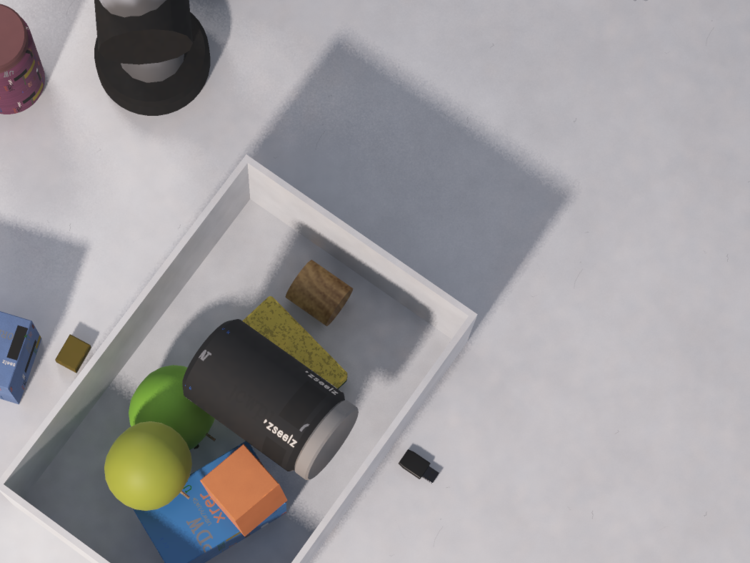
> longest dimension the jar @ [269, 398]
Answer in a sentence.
The span of the jar @ [269, 398] along its longest direction is 0.15 m.
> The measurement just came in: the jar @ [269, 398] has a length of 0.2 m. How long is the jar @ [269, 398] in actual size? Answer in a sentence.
The true length of the jar @ [269, 398], not its pixel size, is 0.2 m.
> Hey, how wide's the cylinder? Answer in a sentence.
The physical width of the cylinder comes out to 0.07 m.
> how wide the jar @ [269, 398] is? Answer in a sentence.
The width across the jar @ [269, 398] works out to 0.11 m.
